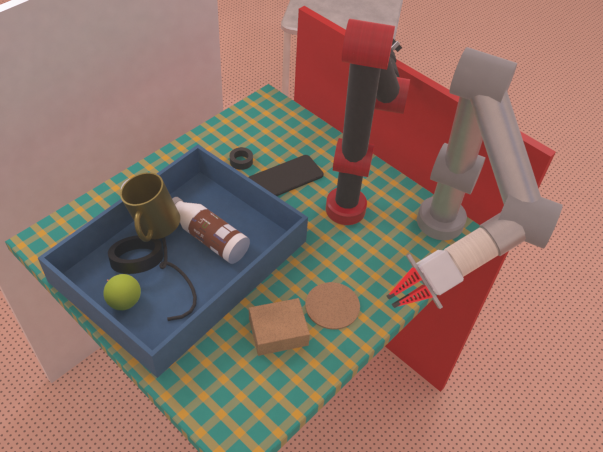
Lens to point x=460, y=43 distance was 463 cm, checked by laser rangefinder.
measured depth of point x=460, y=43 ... 463 cm
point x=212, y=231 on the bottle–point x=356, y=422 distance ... 141 cm
